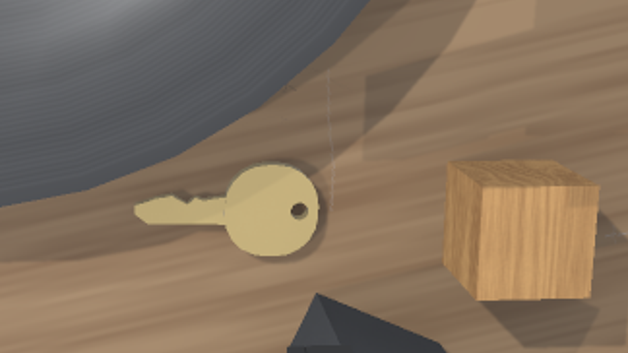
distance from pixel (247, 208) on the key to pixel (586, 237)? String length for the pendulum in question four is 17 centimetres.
roughly 7.2 centimetres

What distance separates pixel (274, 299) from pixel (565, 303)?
roughly 7 centimetres

